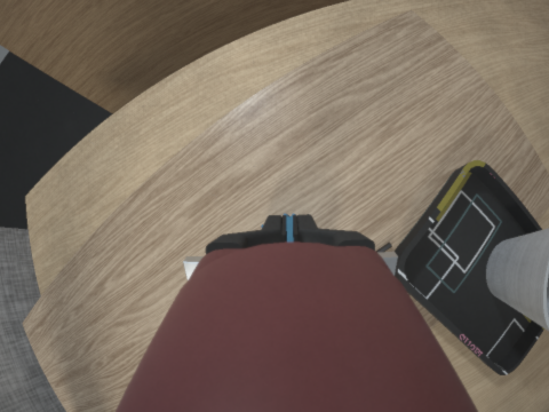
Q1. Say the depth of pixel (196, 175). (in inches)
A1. Approximately 8.3 inches.

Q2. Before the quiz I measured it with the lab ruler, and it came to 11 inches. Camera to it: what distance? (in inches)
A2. 11 inches.

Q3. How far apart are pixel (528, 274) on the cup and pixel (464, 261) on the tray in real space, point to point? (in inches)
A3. Approximately 3.3 inches.

